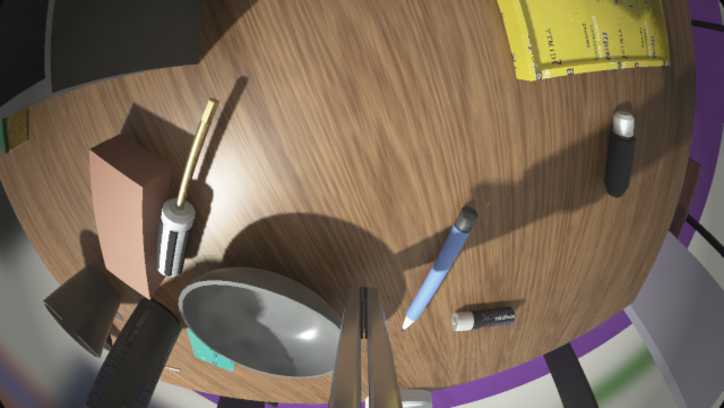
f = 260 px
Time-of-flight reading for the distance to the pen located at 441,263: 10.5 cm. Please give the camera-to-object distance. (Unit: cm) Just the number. 10.5
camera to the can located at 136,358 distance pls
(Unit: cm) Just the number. 9.8
